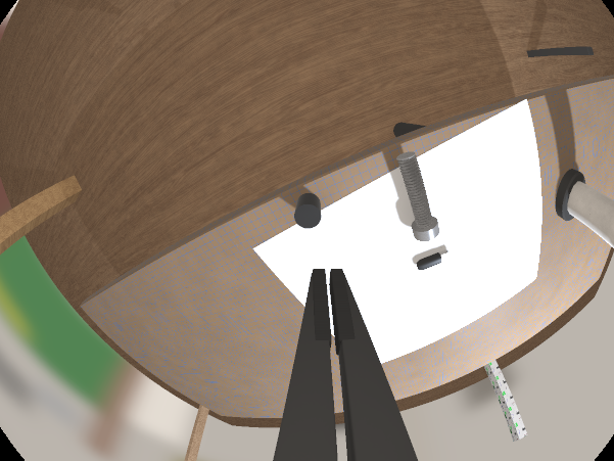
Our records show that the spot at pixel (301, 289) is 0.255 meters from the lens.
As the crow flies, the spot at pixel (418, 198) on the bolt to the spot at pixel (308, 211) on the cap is 0.094 meters.
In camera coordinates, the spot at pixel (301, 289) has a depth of 0.255 meters.
